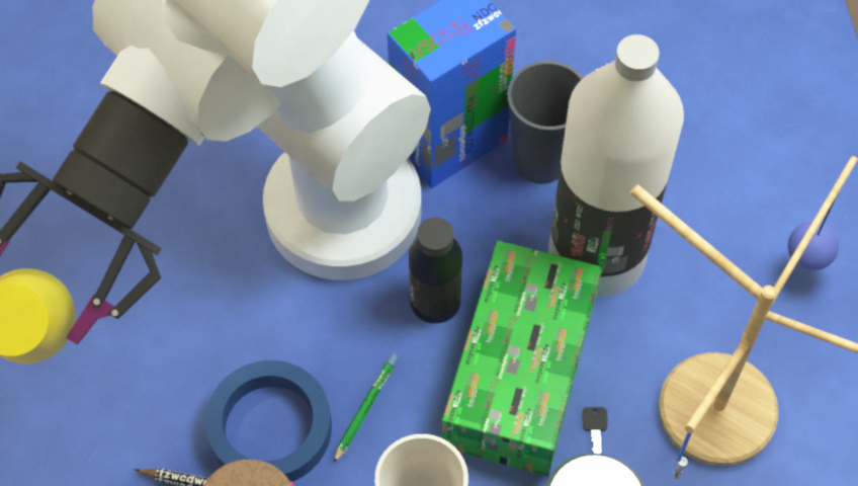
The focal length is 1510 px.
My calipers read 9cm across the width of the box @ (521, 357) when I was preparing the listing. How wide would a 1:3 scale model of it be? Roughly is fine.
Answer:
3cm
